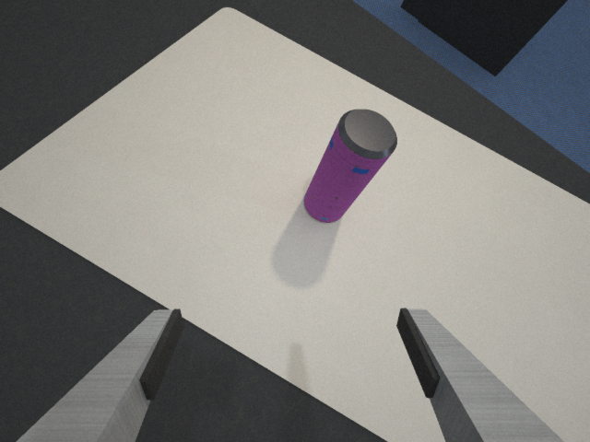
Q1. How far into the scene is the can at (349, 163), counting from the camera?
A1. 24.7 centimeters

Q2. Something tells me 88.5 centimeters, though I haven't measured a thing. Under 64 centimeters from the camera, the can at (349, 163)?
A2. Yes

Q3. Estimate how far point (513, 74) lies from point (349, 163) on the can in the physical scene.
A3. 235.2 centimeters

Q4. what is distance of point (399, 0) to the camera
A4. 202.3 centimeters

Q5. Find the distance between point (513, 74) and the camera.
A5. 191.6 centimeters

